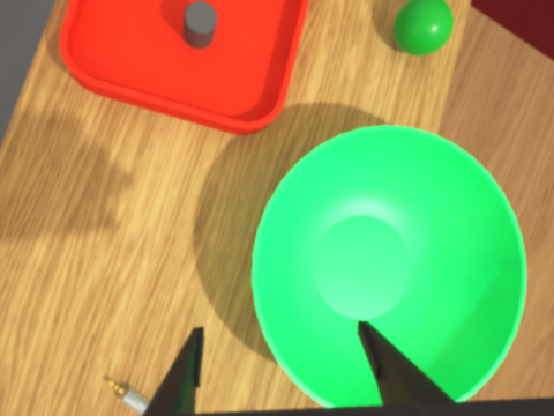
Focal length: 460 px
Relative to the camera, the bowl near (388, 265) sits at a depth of 35.4 centimeters.
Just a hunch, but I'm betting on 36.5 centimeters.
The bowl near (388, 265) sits 35.4 centimeters from the camera.
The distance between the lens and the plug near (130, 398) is 29.8 centimeters.
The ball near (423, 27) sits 33.7 centimeters from the camera.
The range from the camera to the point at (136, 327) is 31.2 centimeters.
